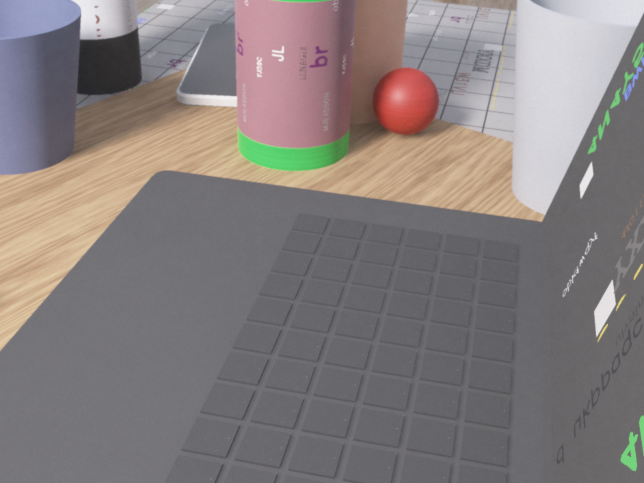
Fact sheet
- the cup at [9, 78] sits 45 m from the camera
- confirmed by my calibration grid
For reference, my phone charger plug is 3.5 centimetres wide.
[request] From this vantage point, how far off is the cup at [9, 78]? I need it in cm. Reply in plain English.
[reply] That 45 m doesn't fit this picture. I'd estimate 45 centimetres.
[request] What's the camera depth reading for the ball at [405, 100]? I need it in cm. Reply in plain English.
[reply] Close to 52.3 centimetres.
